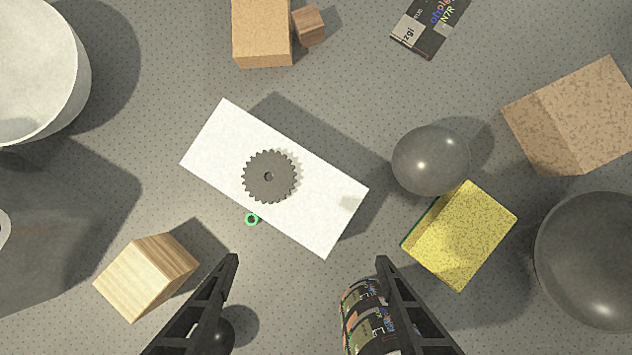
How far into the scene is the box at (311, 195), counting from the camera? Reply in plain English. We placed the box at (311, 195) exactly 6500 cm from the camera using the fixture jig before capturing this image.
6500 cm can't be right. It looks like about 20.8 cm.
